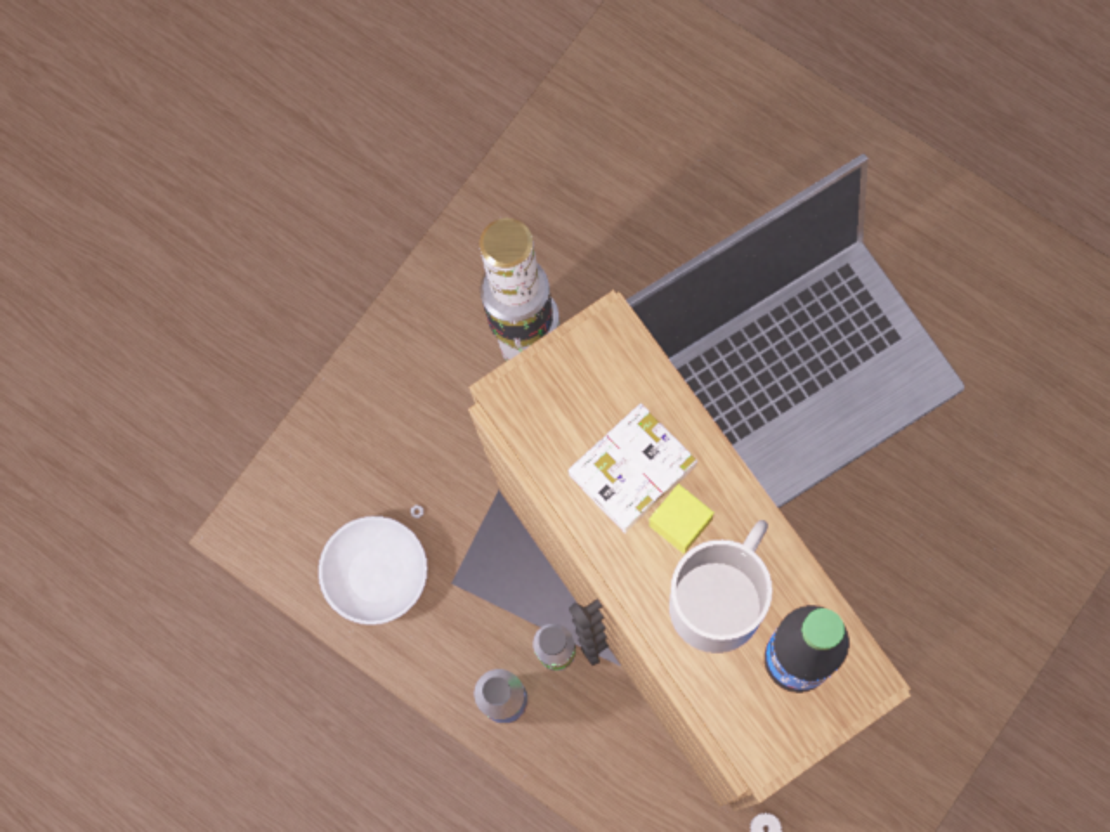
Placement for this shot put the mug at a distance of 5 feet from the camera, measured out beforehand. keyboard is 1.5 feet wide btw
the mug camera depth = 5 feet
